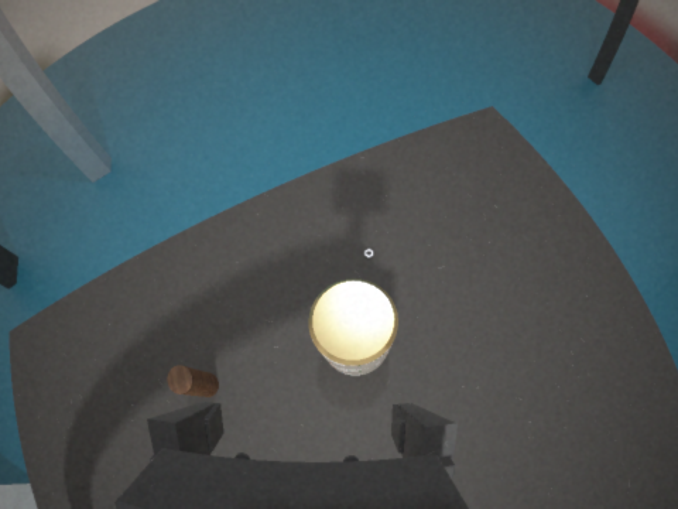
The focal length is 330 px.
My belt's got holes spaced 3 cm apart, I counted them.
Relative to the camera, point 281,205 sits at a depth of 45 cm.
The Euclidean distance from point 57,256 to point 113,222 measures 41.4 cm.
